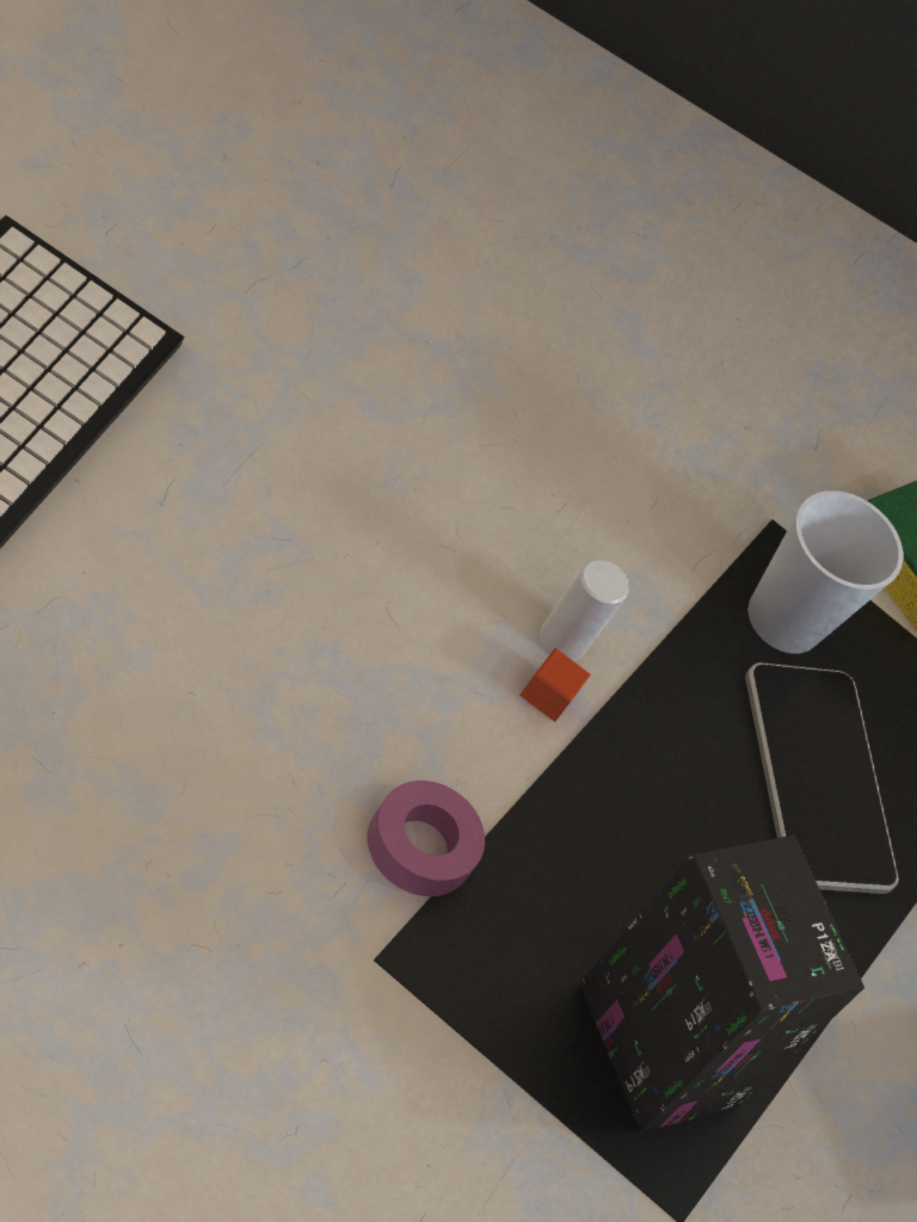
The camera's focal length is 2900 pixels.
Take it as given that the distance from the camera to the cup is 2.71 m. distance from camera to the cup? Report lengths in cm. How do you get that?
Depth ≈ 271.0 cm (given)
No estimate is needed, so the answer is 271.0 cm.
